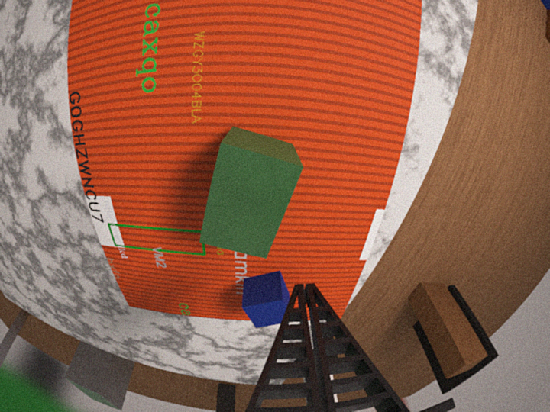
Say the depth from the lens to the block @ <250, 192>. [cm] The block @ <250, 192> is at a depth of 15 cm.
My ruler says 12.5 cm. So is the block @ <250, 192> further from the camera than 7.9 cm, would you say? yes
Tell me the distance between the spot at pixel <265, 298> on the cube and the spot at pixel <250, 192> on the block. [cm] Between the spot at pixel <265, 298> on the cube and the spot at pixel <250, 192> on the block, the distance is 10.9 cm.
